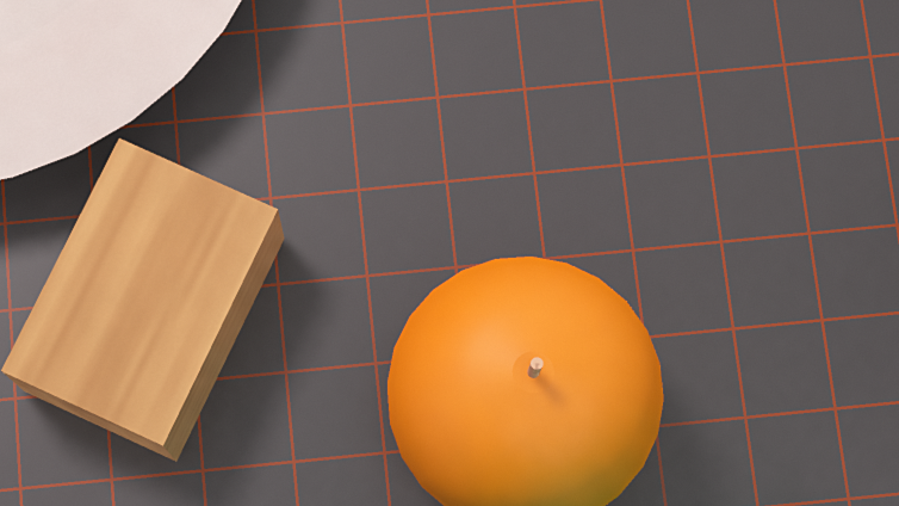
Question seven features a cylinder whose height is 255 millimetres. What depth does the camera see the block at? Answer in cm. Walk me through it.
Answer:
Actual span ≈ 4.5 cm
Opposite edges: (59, 256), (234, 340)
Span in pixels = √((234 - 59)² + (340 - 256)²) = 194 px
Focal length ≈ 1950 px
Distance from the camera = focal length · actual span / span in pixels = 1950 · 4.5 / 194 = 45.2 cm
